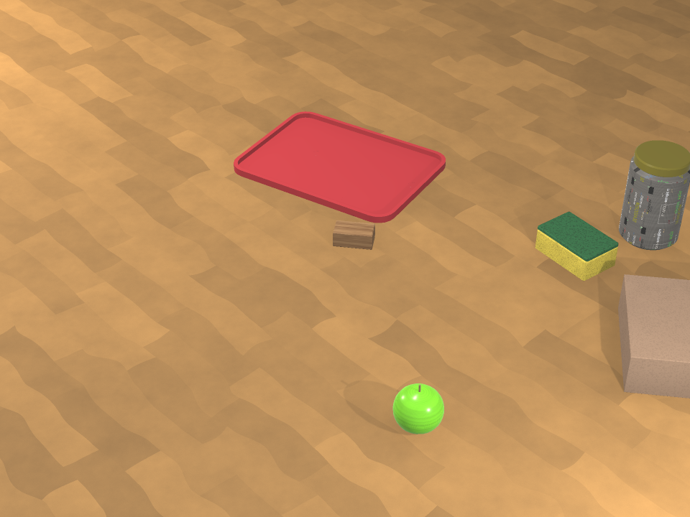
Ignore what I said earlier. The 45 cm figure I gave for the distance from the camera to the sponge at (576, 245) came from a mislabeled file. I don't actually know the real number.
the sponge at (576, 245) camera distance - 168 cm
